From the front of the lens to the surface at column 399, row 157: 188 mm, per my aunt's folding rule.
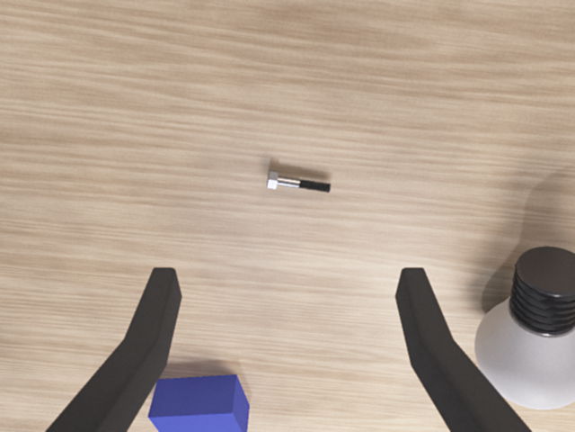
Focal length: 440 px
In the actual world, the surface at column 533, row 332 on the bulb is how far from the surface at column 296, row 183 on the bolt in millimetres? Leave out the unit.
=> 127
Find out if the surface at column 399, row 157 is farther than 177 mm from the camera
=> Yes
